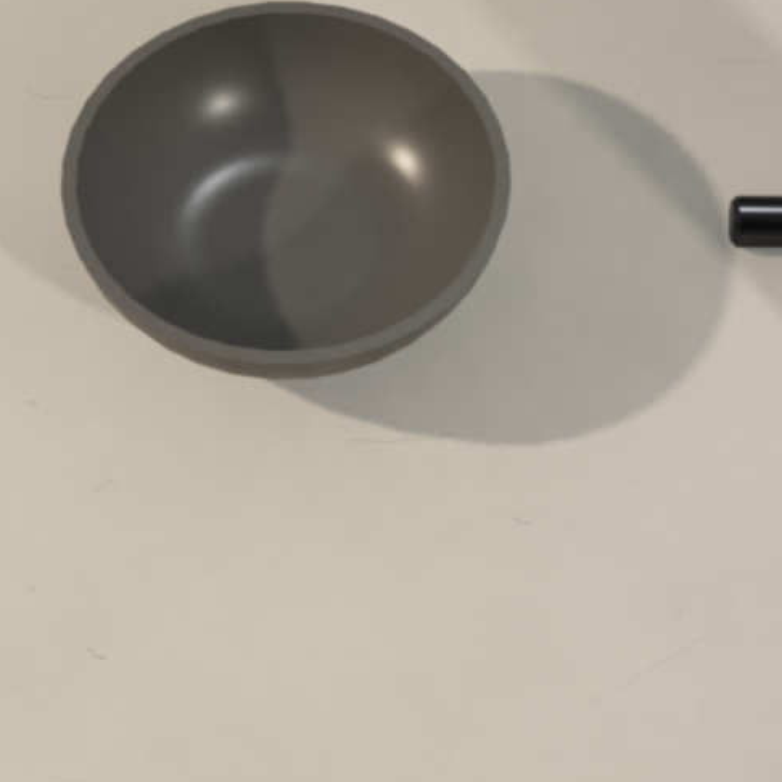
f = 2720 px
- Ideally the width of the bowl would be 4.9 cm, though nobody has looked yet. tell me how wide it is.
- Just about 8.9 cm.
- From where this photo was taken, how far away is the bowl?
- It's 57.2 cm away.
